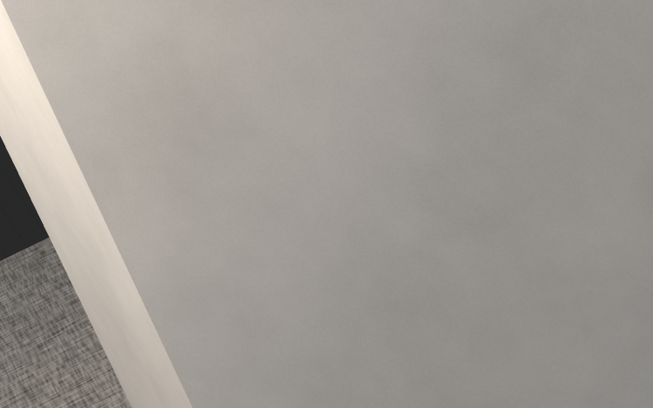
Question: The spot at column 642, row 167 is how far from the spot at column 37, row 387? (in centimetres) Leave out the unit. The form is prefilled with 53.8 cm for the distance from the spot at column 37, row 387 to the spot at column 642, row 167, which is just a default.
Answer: 81.1

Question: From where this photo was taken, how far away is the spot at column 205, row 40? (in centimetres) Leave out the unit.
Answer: 63.7

